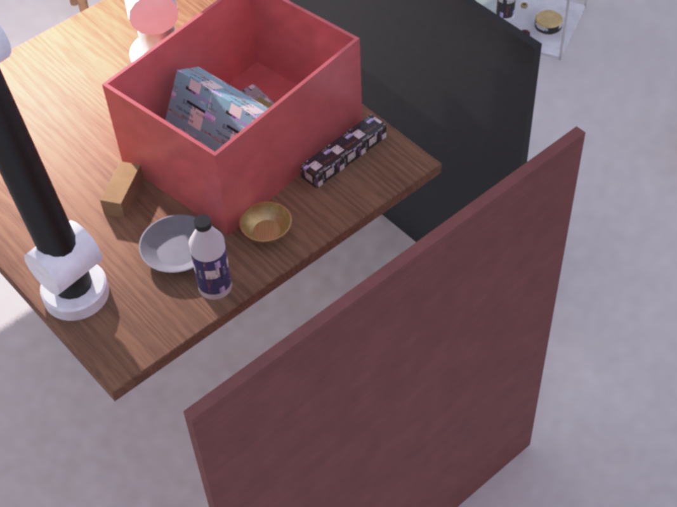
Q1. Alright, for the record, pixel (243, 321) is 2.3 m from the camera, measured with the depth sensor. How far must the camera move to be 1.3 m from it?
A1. 1 m

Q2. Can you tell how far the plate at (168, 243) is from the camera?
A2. About 1.71 m

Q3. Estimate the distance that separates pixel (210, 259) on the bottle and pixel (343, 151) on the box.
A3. About 0.32 m

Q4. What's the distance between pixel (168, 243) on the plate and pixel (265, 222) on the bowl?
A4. About 0.15 m

